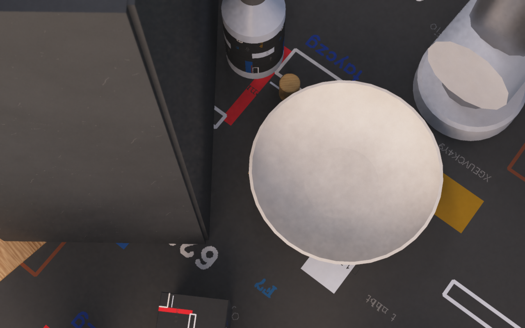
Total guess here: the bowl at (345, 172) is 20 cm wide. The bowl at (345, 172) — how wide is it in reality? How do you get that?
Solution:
Distance from the camera ~ 78.1 cm
Opposite edges: (249, 172), (442, 172)
Size in pixels = 442 - 249 = 193 px
Focal length ~ 780 px
Real size = distance from the camera * size in pixels / focal length = 78.1 * 193 / 780 = 19.3 cm
